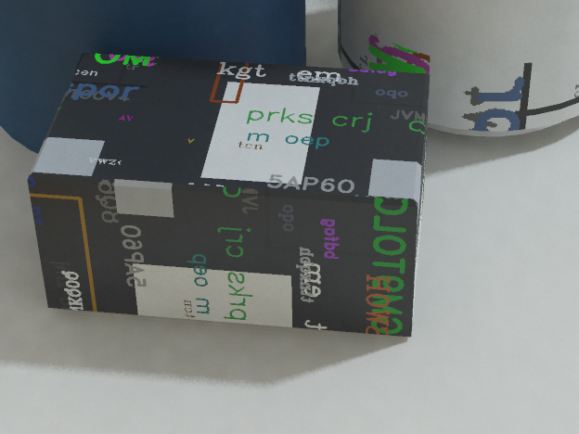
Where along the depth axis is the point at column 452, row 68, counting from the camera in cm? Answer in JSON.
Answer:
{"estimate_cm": 28.9}
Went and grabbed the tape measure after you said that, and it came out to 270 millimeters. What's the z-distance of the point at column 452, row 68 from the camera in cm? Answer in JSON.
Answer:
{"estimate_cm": 27}
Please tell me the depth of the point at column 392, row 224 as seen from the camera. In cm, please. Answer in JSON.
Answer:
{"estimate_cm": 22.7}
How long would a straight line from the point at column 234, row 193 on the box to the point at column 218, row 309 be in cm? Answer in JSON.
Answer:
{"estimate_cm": 2.6}
